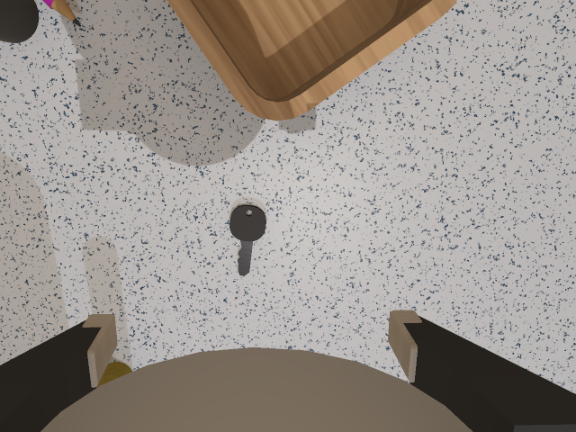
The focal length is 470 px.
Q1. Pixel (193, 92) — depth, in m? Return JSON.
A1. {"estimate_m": 0.269}

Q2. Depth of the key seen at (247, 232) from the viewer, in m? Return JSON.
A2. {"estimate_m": 0.289}

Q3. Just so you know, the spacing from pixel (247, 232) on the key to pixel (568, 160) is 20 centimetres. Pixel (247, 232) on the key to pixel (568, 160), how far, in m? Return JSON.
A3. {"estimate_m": 0.2}

